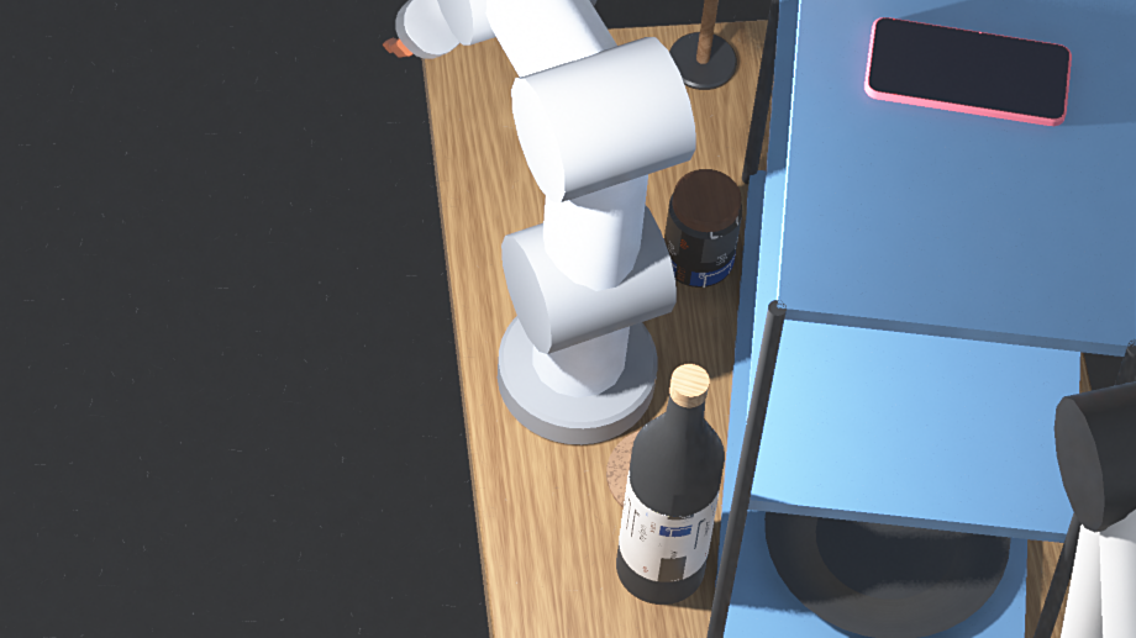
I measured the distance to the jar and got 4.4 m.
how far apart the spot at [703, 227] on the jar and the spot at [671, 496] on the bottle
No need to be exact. ~0.4 m.
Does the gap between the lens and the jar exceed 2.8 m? Yes.
